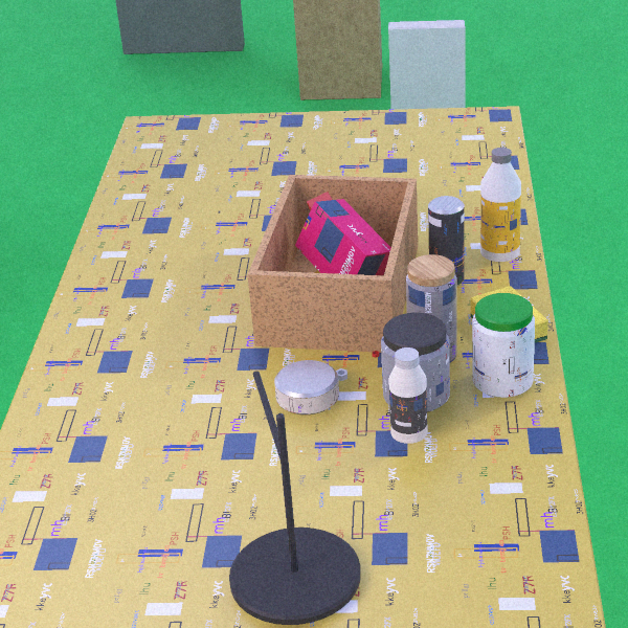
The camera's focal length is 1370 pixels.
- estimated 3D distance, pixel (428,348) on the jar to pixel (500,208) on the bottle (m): 0.4
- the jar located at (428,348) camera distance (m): 1.76
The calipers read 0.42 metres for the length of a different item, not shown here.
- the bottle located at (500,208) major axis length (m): 0.18
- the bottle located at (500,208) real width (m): 0.06
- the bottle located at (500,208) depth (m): 2.08
